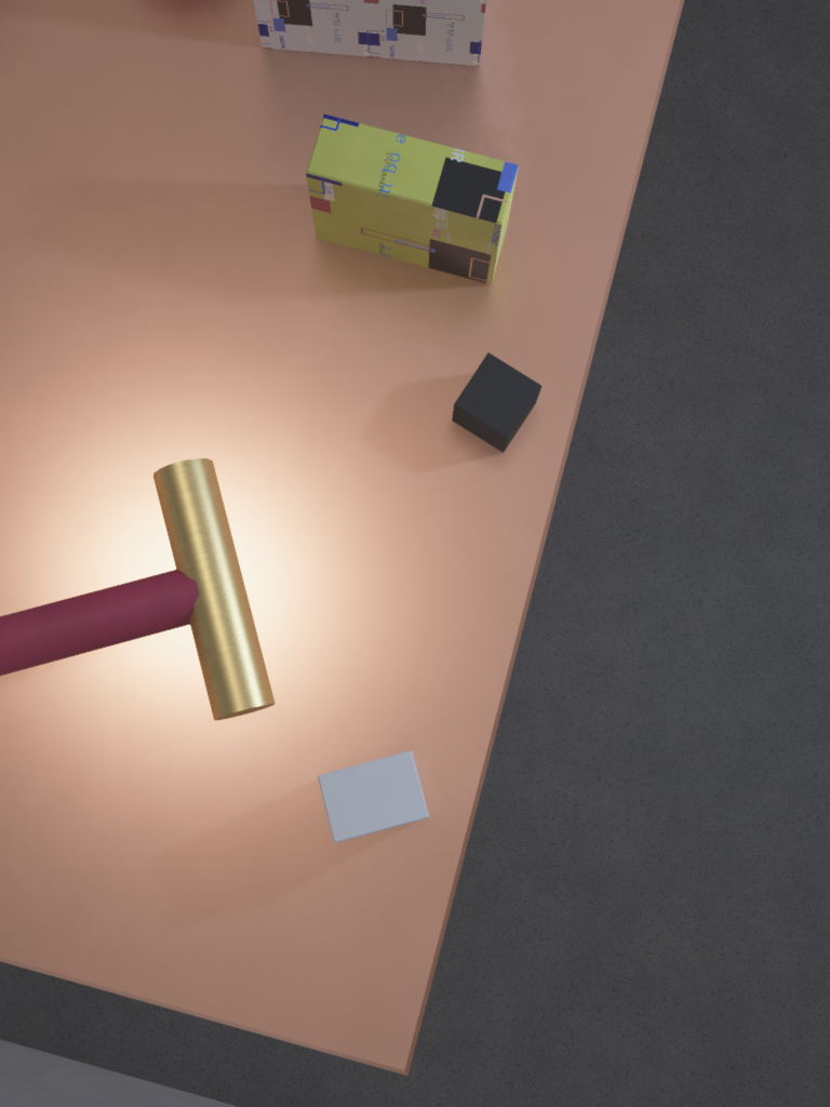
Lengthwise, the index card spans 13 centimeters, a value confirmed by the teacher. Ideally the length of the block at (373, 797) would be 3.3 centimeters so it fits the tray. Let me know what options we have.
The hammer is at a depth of 57.5 centimeters.
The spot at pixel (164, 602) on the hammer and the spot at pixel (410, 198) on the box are 19.7 centimeters apart.
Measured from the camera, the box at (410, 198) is 55.9 centimeters away.
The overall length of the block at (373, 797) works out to 3.9 centimeters.
